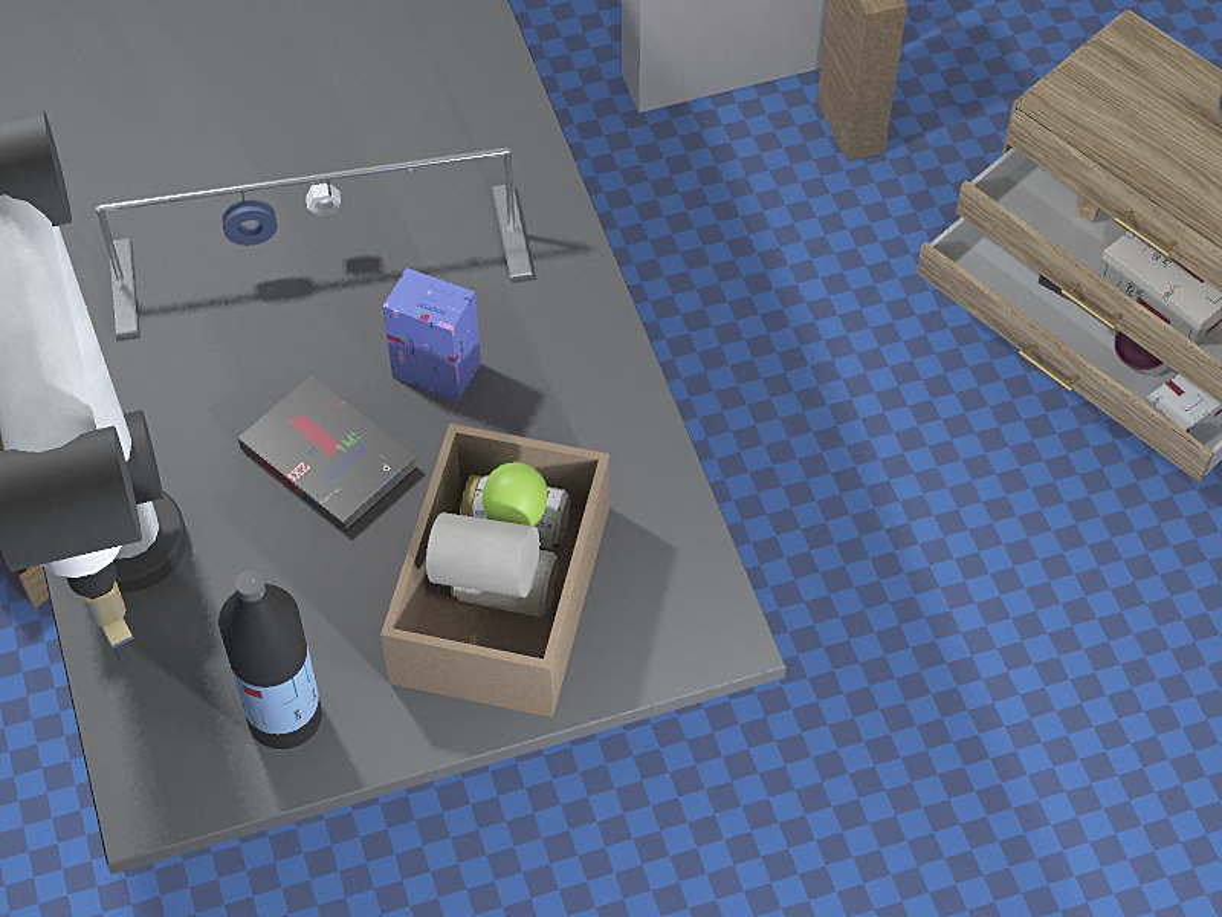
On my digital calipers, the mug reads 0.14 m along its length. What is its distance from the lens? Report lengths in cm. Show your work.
Real size = 14.0 cm (your figure)
Edge pixels: (427, 546), (536, 563)
Size in the image = √((536 − 427)² + (563 − 546)²) = 110 px
Focal length ≈ 2230 px
Depth = focal length × real size / size in the image = 2230 × 14.0 / 110 = 283.8 cm
